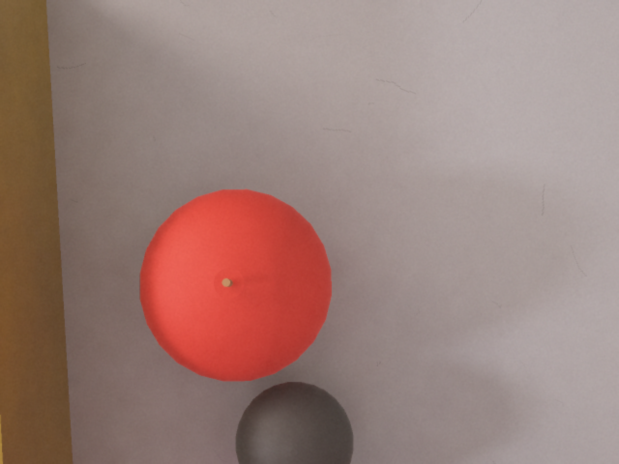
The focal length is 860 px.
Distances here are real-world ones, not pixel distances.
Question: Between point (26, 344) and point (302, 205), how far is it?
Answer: 0.116 metres

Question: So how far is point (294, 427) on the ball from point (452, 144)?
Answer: 0.129 metres

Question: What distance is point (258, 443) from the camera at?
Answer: 0.293 metres

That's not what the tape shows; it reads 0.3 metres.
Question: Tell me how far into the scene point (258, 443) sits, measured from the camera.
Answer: 0.3 metres

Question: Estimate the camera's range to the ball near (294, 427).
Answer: 0.298 metres

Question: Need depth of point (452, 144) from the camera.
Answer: 0.349 metres

